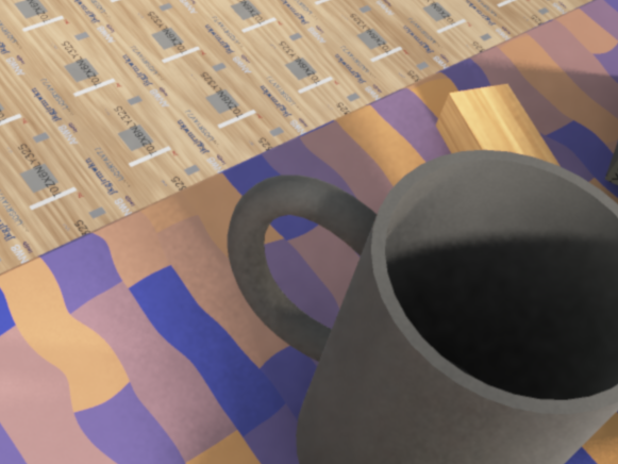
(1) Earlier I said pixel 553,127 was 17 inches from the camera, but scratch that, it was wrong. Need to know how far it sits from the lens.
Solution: 14.6 inches
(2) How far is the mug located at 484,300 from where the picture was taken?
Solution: 10.5 inches
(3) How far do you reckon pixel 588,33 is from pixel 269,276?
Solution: 8.6 inches
